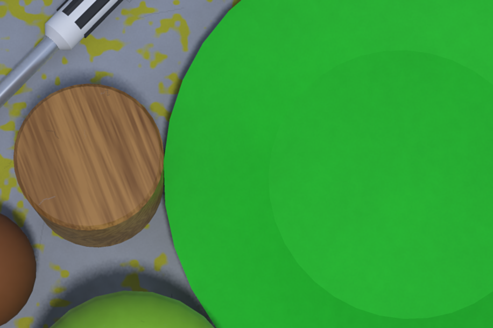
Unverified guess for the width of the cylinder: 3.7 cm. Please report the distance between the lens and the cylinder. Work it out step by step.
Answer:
True size ≈ 4.8 cm
Opposite edges: (14, 165), (163, 165)
Apparent size = 163 − 14 = 149 px
Focal length ≈ 970 px
Depth = focal length × true size ÷ apparent size = 970 × 4.8 ÷ 149 = 31.2 cm
